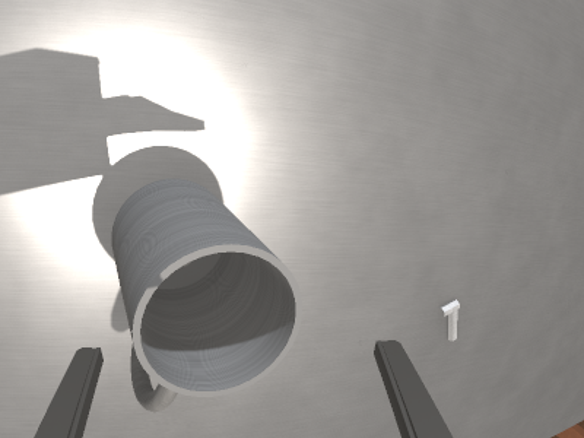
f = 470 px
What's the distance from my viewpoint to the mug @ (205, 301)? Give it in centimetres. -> 25.9 cm
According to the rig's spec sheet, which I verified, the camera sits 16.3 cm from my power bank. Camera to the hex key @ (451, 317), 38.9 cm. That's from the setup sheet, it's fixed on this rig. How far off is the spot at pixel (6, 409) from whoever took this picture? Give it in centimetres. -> 25.5 cm
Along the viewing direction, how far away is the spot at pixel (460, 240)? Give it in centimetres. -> 37.2 cm
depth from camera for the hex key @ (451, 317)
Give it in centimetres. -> 38.9 cm
